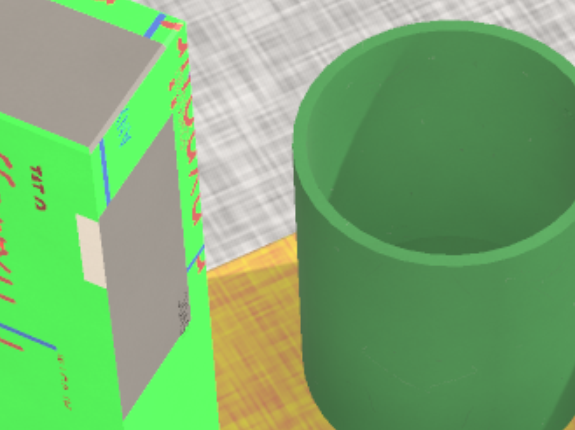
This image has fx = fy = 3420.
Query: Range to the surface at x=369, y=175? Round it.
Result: 31 inches
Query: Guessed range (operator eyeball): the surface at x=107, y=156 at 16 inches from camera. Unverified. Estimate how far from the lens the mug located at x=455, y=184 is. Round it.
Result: 32 inches
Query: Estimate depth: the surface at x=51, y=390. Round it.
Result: 27 inches
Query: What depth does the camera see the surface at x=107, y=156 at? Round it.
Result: 24 inches
